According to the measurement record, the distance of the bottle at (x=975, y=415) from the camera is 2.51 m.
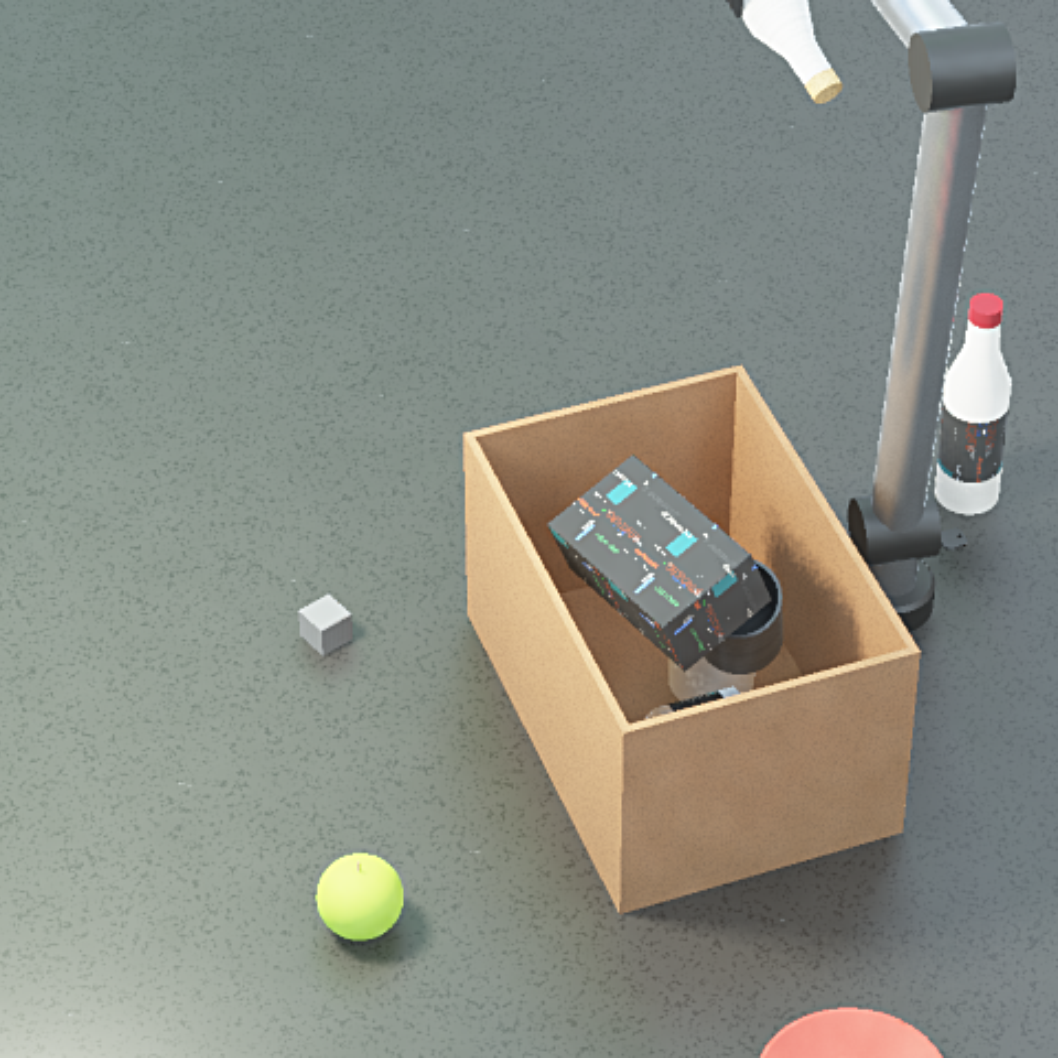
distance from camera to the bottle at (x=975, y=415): 2.51 m
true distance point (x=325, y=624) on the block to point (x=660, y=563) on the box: 0.27 m
